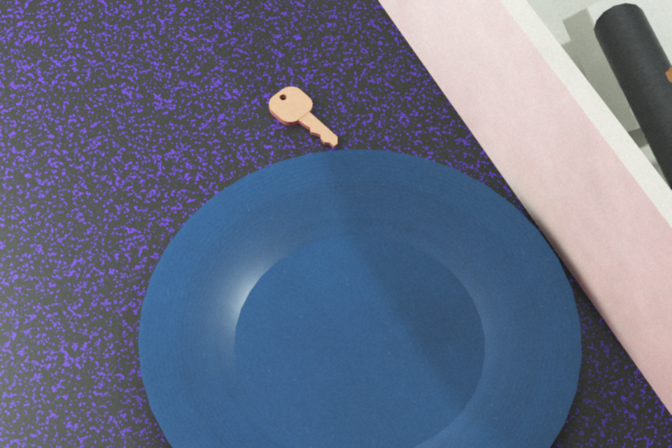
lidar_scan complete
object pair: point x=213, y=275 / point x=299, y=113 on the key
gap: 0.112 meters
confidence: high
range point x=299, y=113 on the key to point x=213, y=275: 0.112 meters
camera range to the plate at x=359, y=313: 0.862 meters
